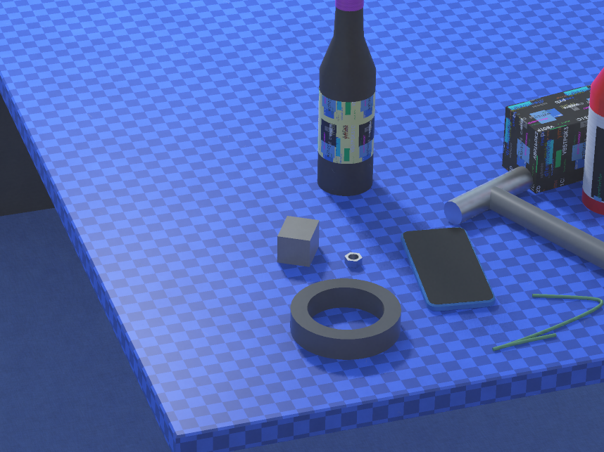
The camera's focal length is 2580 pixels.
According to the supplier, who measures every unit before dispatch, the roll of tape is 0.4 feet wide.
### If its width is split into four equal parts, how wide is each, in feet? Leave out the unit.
0.1

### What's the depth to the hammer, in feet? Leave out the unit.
9.9

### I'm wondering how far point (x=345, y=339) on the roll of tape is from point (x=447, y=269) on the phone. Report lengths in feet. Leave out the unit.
0.7

